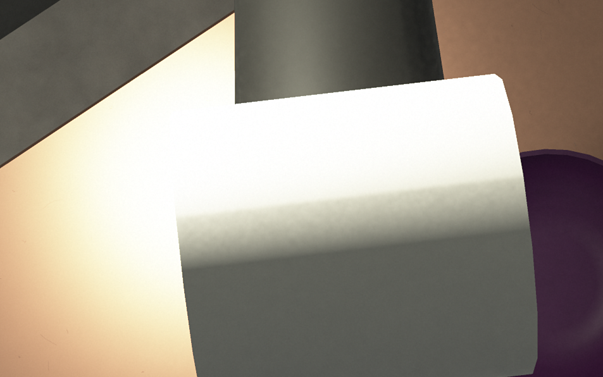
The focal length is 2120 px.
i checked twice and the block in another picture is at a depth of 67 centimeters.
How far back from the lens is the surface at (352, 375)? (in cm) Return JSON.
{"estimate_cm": 48.4}
